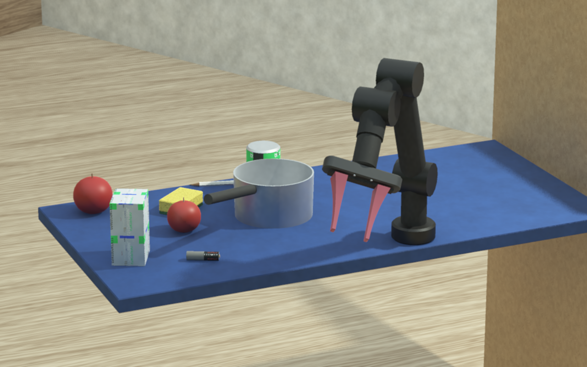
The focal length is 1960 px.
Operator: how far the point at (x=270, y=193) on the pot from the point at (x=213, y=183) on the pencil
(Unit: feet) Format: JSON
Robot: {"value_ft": 1}
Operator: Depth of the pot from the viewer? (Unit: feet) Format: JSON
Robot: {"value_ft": 13.3}
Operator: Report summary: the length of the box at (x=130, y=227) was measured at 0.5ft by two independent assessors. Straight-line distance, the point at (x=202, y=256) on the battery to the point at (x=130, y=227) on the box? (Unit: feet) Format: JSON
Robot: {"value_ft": 0.5}
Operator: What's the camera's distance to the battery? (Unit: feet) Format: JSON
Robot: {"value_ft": 12.8}
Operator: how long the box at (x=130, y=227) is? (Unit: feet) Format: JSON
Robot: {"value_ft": 0.5}
